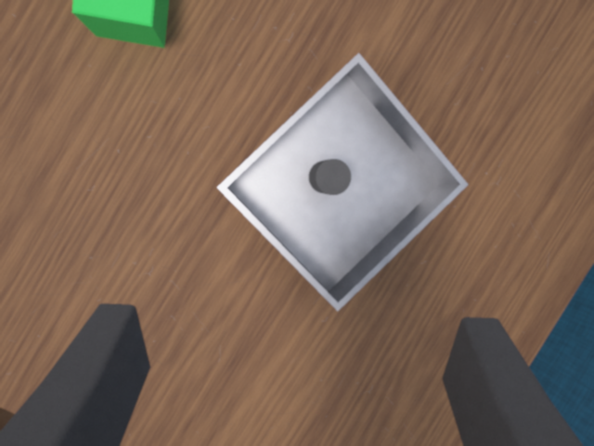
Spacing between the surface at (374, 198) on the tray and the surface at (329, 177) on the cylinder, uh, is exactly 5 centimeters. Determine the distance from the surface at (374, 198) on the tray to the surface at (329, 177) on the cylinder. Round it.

5 centimeters

